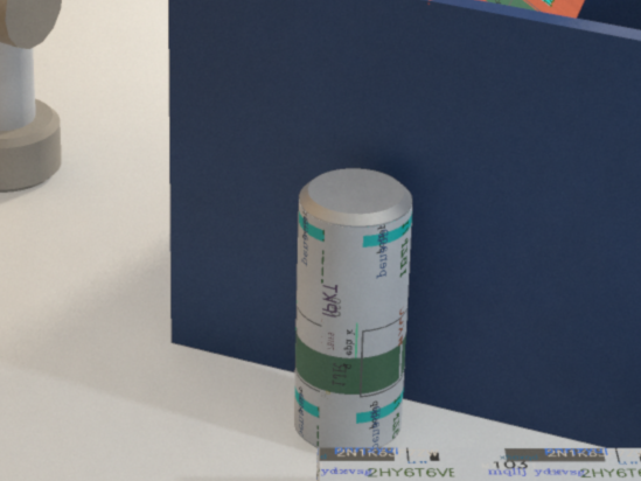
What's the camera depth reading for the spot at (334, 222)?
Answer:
102.2 cm
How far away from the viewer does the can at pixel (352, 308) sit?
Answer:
104.2 cm
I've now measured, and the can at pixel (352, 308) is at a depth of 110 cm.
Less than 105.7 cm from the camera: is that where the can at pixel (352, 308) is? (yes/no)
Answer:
no
